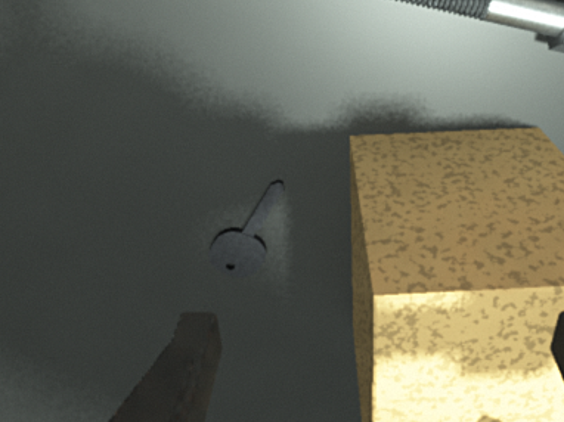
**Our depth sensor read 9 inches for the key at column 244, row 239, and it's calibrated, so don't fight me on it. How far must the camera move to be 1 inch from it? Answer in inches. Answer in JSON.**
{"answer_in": 8}

